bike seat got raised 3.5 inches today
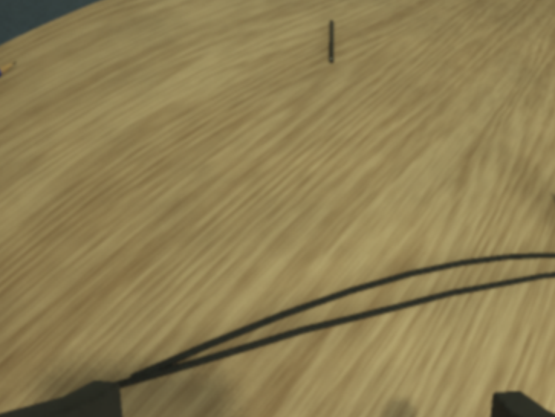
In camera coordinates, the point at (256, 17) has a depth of 15.6 inches.
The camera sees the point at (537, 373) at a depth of 7.6 inches.
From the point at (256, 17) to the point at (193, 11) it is 2 inches.
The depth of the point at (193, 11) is 15.5 inches.
